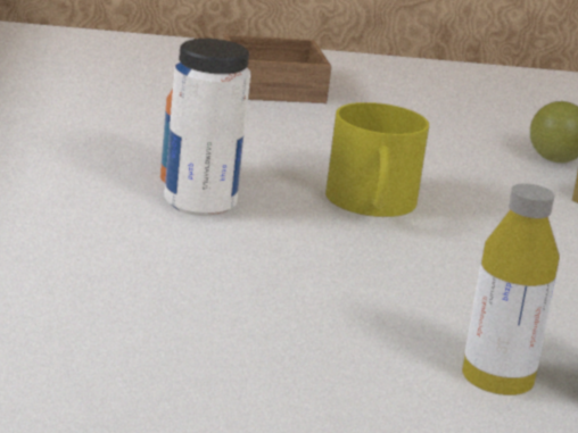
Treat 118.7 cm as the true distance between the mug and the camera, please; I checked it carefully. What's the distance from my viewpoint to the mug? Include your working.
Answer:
Depth ≈ 118.7 cm (from the question)
Answer: 118.7 cm
